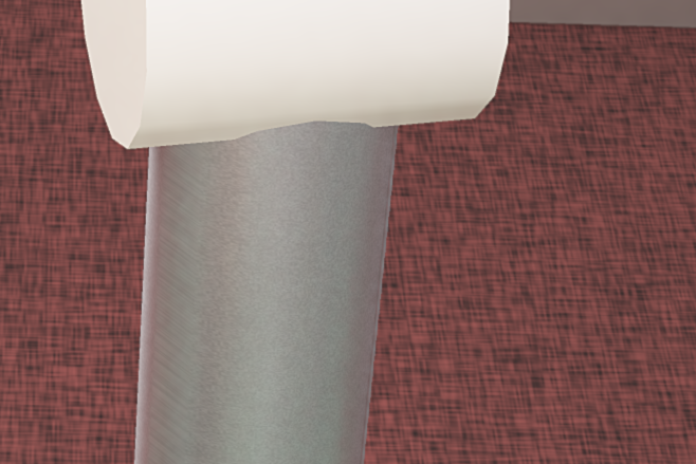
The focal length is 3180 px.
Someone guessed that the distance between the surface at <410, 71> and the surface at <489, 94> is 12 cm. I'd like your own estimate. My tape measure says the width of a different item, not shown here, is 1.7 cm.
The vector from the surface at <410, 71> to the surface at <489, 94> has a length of 2.3 cm.
